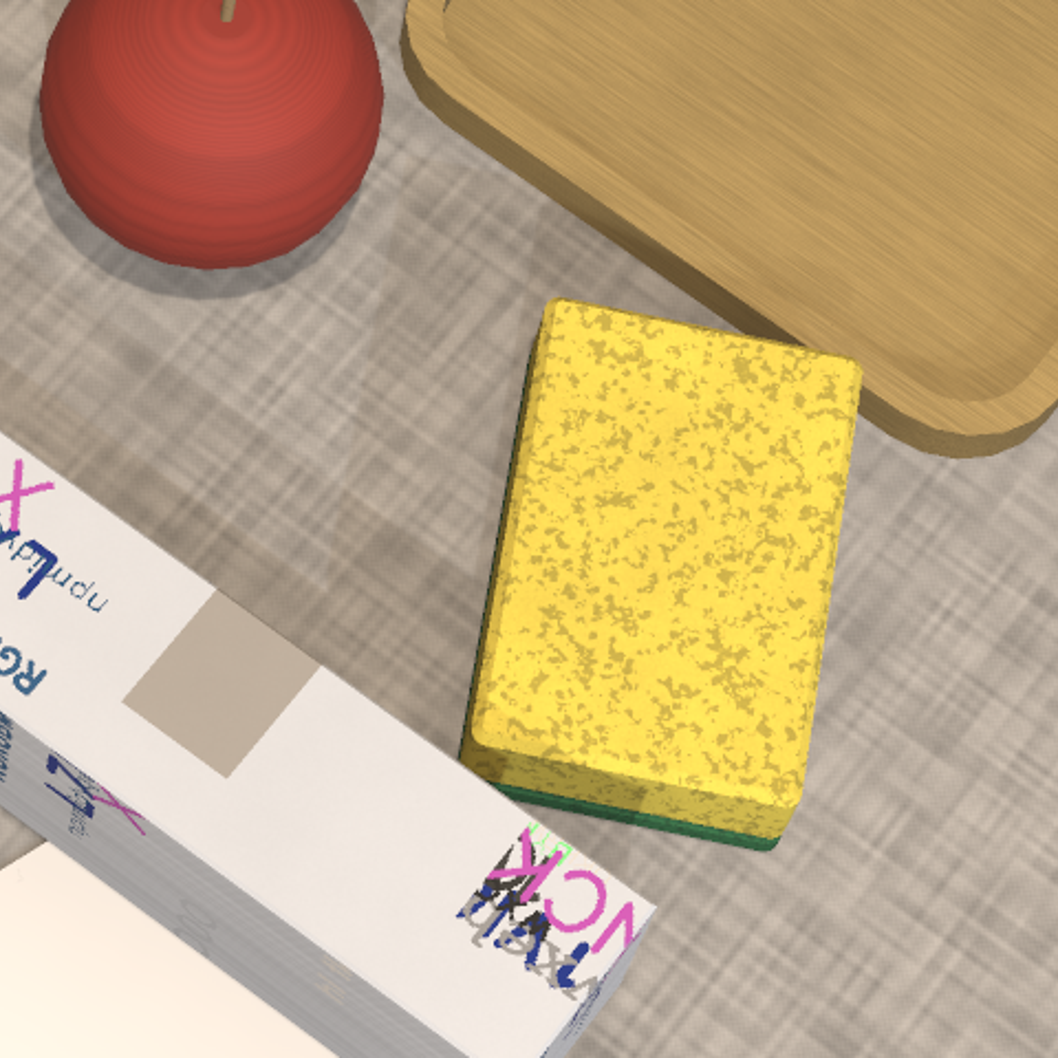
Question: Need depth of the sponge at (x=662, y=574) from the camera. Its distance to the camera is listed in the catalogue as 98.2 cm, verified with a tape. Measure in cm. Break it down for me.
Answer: Distance from the camera = 98.2 cm (given)
Answer: 98.2 cm
